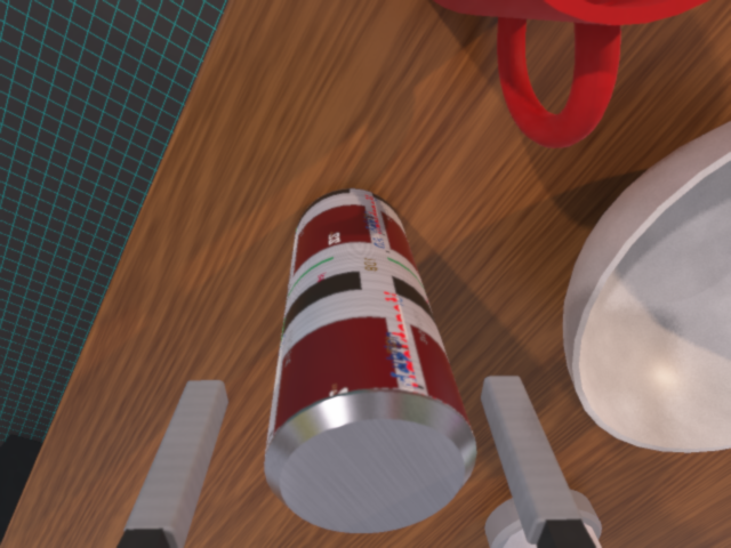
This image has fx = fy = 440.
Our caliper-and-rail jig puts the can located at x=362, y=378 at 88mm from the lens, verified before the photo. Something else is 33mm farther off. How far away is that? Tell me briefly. It works out to 121mm.
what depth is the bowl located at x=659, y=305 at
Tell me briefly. It's 223mm away.
